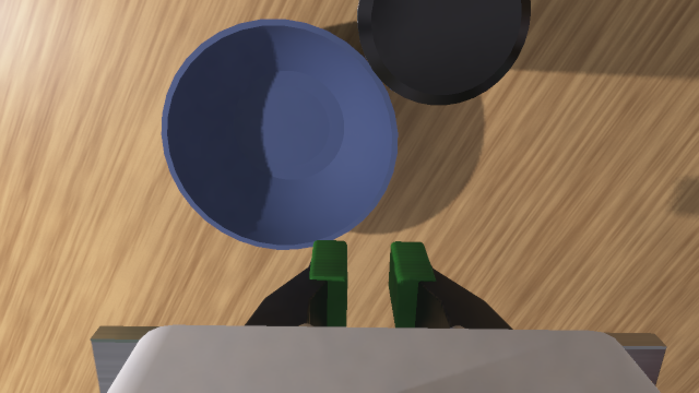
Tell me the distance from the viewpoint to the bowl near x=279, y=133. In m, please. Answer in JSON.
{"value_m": 0.298}
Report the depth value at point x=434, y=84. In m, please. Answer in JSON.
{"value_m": 0.159}
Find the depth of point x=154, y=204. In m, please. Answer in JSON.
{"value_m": 0.319}
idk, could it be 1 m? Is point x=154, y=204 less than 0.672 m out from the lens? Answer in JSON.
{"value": true}
